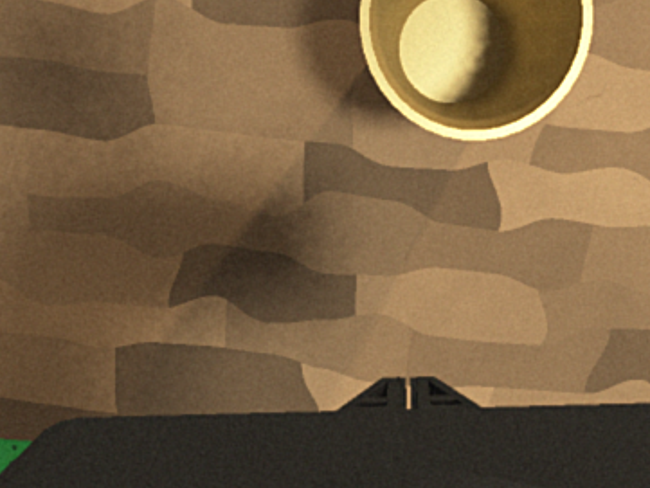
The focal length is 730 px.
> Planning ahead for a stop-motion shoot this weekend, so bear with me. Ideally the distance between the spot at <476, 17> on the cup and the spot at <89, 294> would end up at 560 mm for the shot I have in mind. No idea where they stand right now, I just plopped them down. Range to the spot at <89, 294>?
379 mm.
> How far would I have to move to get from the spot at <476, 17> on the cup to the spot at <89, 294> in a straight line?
231 mm.
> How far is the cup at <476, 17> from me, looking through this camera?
337 mm.
